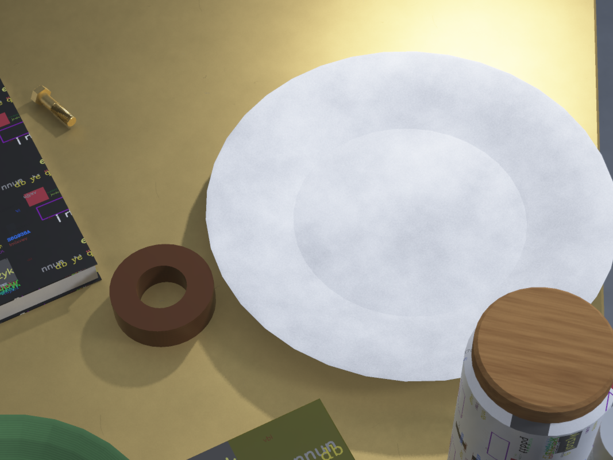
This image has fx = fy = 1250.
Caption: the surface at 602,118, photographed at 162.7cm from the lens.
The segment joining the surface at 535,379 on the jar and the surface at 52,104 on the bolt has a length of 37.8cm.
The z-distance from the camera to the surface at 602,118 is 162.7cm.
